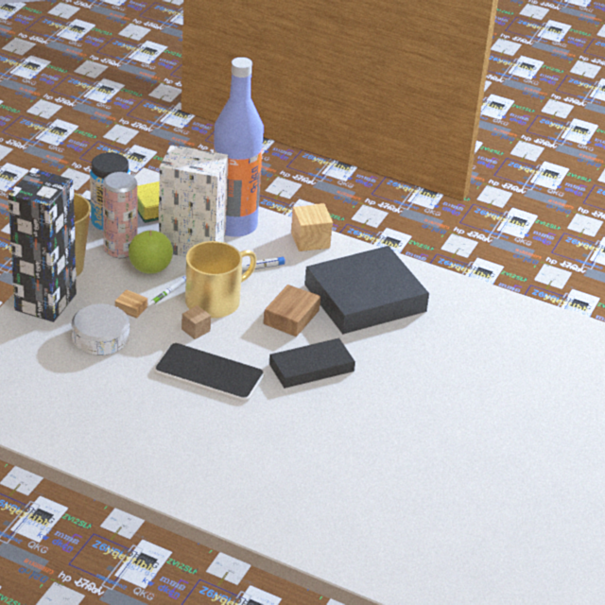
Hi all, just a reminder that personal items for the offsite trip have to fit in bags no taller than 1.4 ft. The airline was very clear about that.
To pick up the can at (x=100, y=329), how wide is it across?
0.3 ft

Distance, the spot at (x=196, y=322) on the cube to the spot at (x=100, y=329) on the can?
0.5 ft

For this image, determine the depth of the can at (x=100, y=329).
8.1 ft

